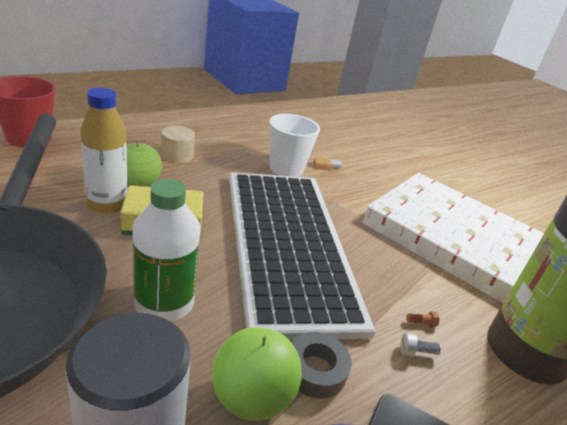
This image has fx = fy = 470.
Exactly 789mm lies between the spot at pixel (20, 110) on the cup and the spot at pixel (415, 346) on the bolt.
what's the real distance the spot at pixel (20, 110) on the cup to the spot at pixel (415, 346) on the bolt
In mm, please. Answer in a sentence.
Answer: The direct distance between the spot at pixel (20, 110) on the cup and the spot at pixel (415, 346) on the bolt works out to 789mm.
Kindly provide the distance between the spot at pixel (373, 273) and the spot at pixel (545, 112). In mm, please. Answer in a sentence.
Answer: The distance from the spot at pixel (373, 273) to the spot at pixel (545, 112) is 1322mm.
